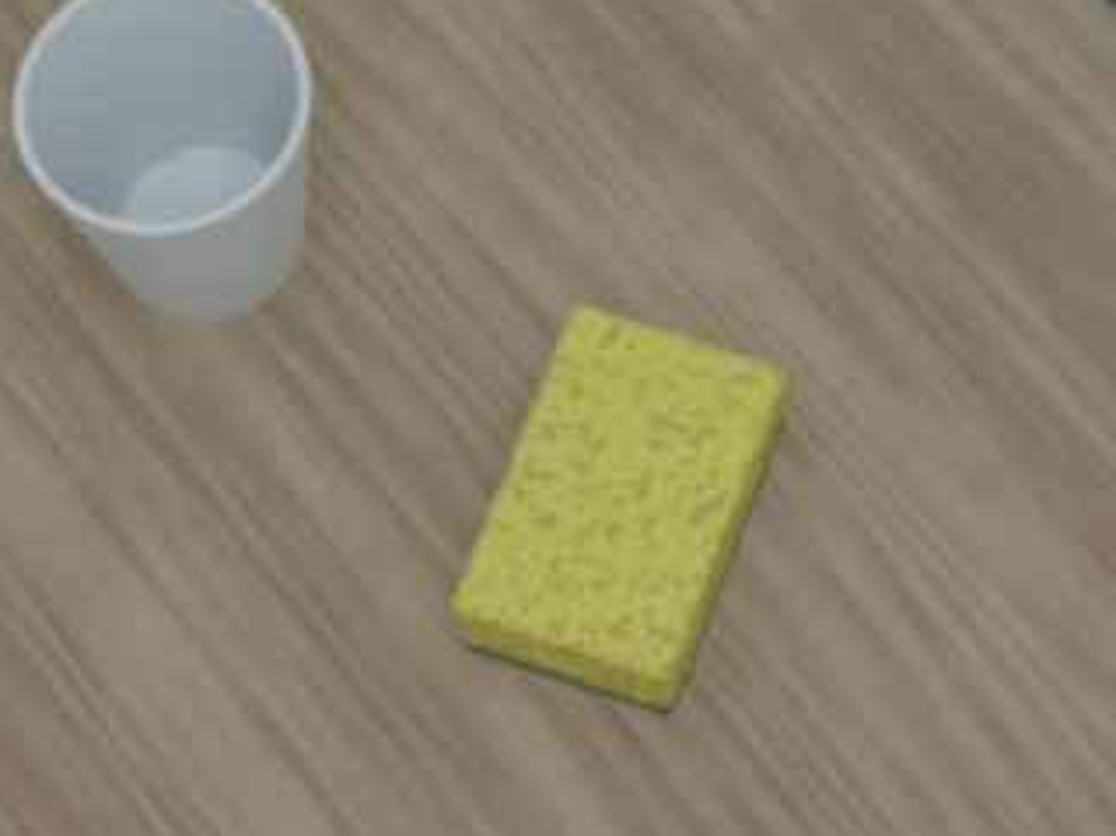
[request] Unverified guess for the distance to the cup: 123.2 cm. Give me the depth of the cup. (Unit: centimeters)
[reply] 111.6
